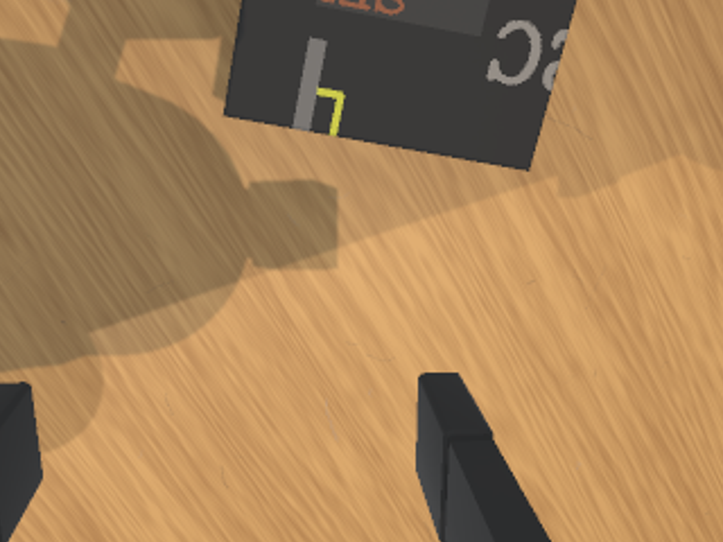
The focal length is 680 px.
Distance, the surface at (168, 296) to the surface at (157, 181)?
3.7cm

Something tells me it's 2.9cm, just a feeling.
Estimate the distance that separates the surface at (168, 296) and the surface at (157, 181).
3.7cm

